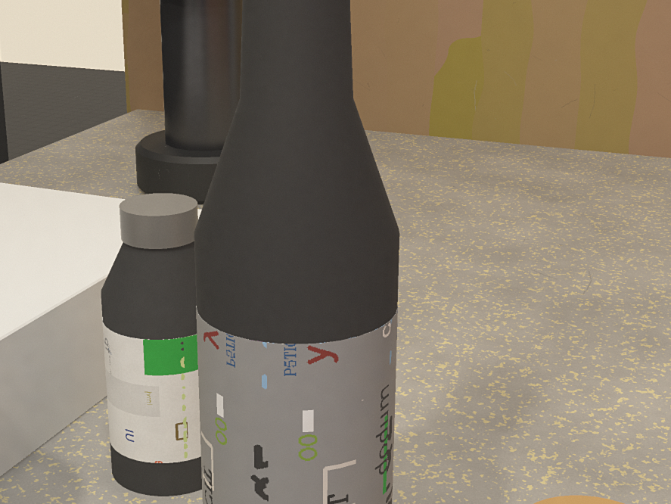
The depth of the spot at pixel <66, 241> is 57.1 cm.
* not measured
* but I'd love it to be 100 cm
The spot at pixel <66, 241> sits 57.1 cm from the camera.
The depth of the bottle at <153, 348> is 43.7 cm.
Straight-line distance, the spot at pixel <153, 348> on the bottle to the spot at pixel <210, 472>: 9.9 cm.
